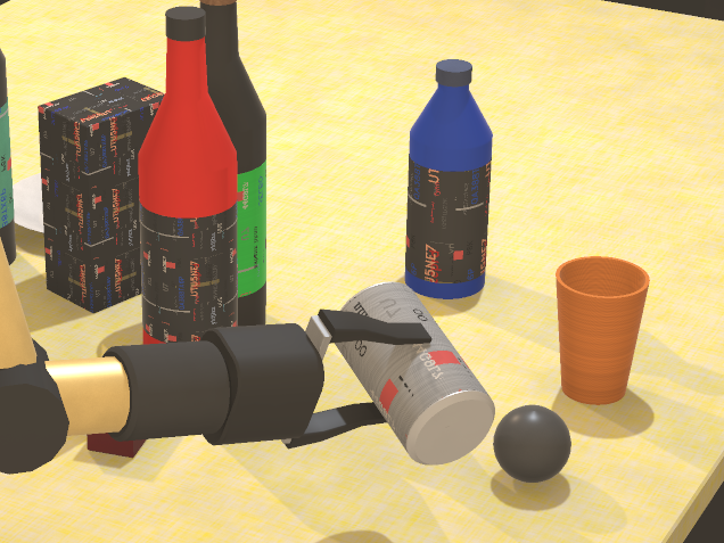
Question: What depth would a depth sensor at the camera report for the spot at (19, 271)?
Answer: approx. 1.87 m

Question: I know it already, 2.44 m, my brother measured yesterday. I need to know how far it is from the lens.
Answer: 2.44 m

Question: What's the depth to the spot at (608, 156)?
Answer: approx. 2.77 m

